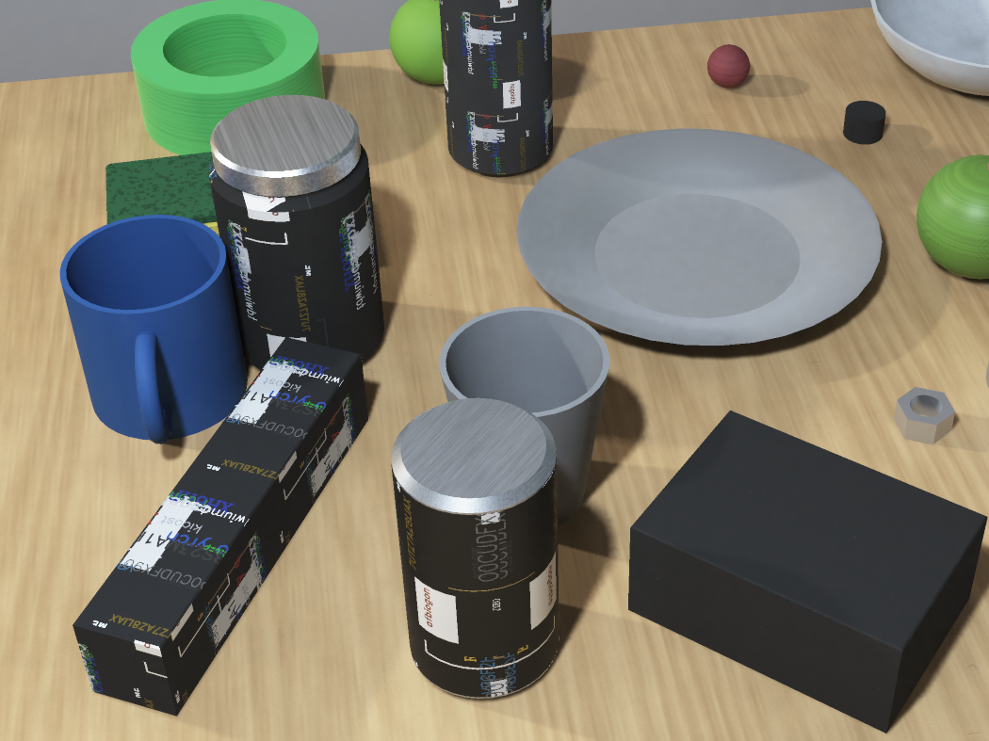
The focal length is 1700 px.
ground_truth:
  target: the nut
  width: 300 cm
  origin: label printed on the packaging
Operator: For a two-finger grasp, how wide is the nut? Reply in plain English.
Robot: Roughly 2.9 cm. The 300 cm figure must have the wrong number or unit.
